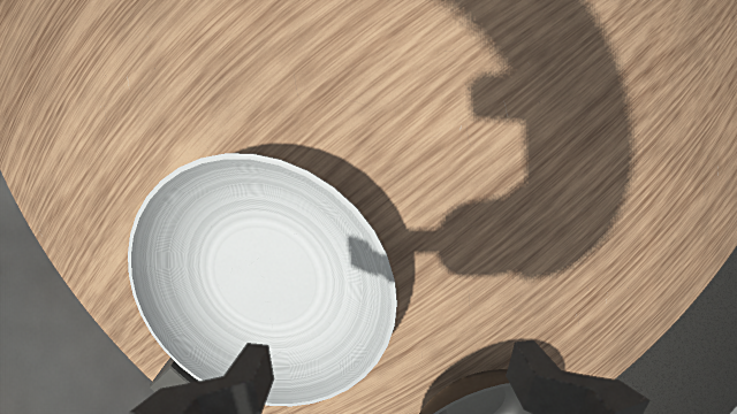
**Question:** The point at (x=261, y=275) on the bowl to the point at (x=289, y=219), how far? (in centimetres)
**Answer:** 4.8 cm.

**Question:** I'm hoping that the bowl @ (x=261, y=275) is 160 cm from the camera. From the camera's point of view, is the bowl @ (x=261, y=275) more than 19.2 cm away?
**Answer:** Yes.

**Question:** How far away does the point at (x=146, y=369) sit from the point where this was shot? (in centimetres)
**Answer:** 26.1 cm.

